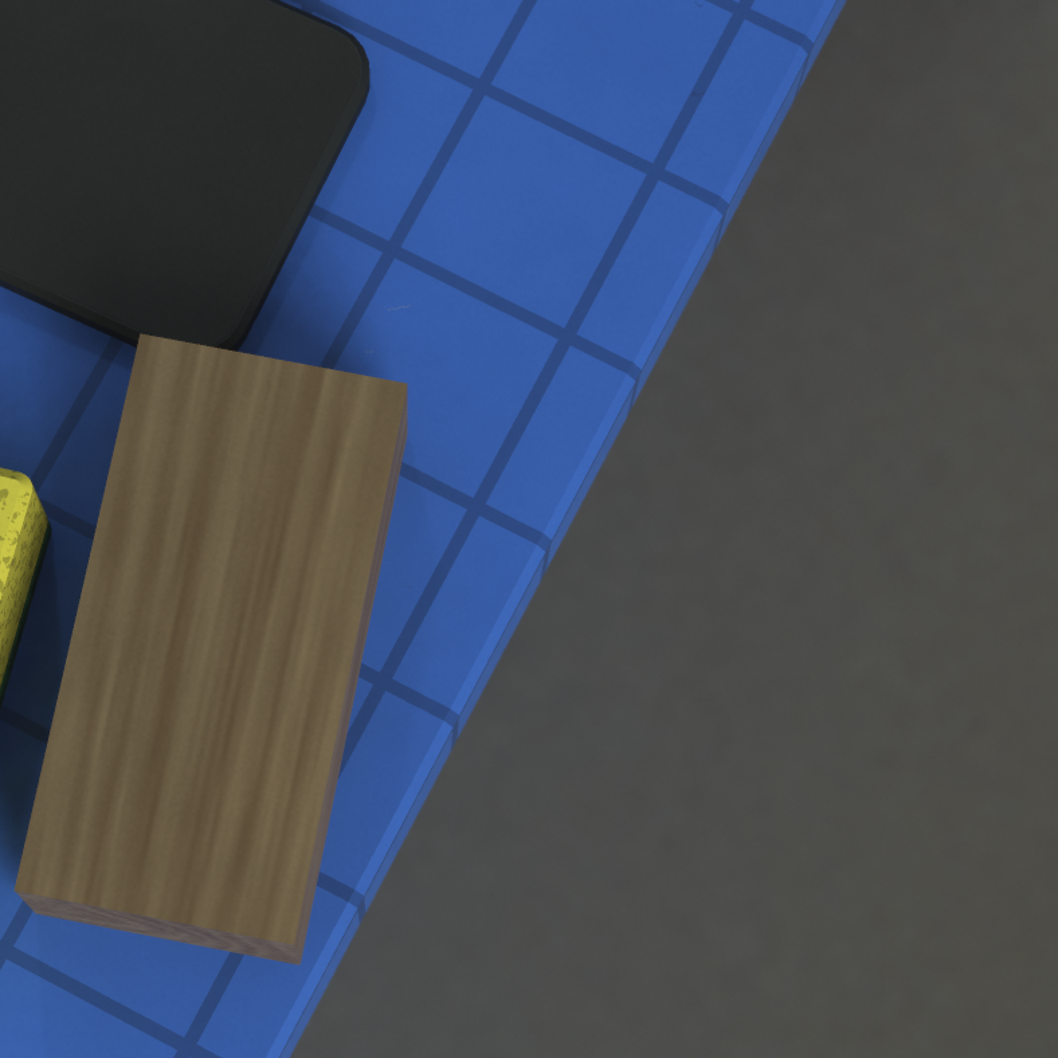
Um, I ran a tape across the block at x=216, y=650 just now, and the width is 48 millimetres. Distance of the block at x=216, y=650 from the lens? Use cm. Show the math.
Actual size: about 4.8 cm (as stated)
Endpoints: (76, 619), (357, 676)
Size in the image = sqrt((357 - 76)^2 + (676 - 619)^2) = 287 px
Focal length: about 3070 px
Distance = focal length * actual size / size in the image = 3070 * 4.8 / 287 = 51.3 cm
